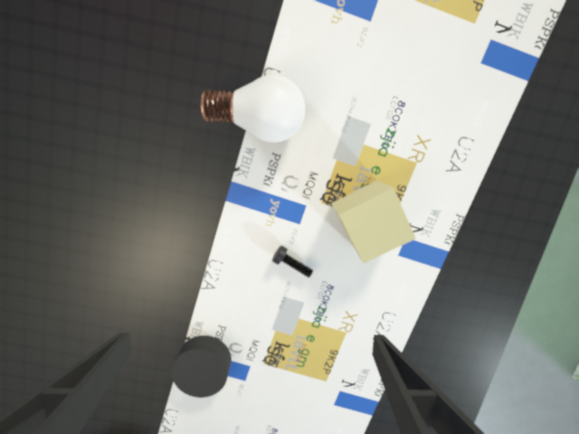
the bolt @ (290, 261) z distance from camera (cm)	32.2
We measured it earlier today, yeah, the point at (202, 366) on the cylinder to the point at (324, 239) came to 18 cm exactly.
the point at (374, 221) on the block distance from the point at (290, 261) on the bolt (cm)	9.3
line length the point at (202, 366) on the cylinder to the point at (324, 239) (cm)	18
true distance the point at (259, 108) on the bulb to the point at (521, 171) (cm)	25.8
